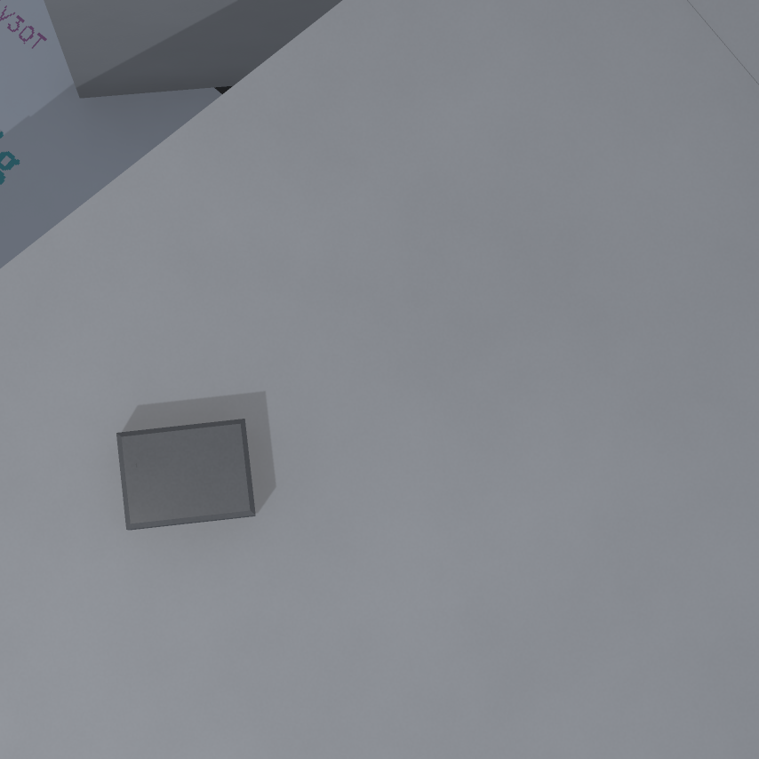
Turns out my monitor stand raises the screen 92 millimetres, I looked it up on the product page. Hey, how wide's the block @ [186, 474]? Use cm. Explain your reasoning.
Depth ~ 49.0 cm
Edge pixels: (121, 481), (250, 467)
Size in pixels = sqrt((250 - 121)**2 + (481 - 467)**2) = 130 px
Focal length ~ 1890 px
Physical size = depth * size in pixels / focal length = 49.0 * 130 / 1890 = 3.4 cm
